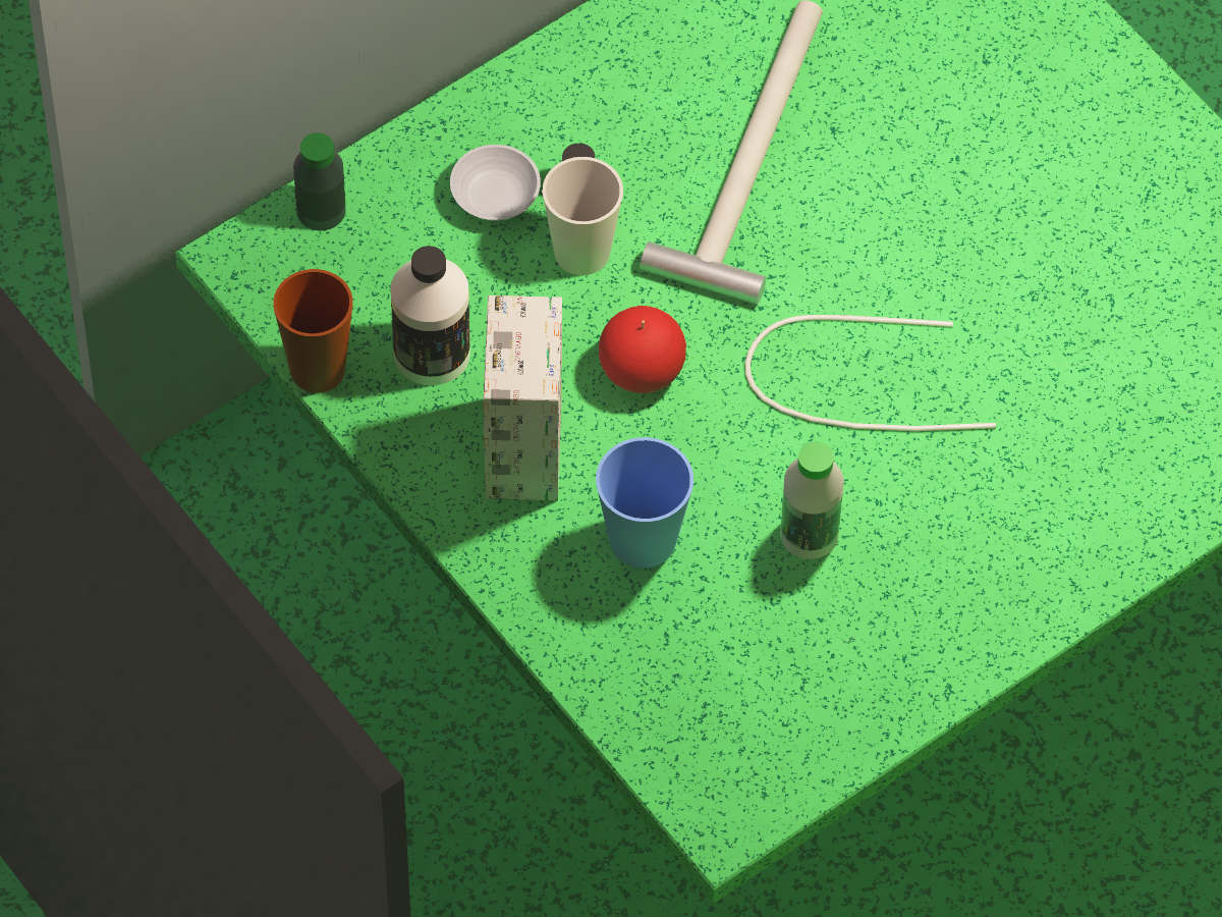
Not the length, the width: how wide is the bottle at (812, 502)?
roughly 0.05 m
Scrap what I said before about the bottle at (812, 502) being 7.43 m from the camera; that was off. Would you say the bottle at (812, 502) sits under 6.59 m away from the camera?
yes
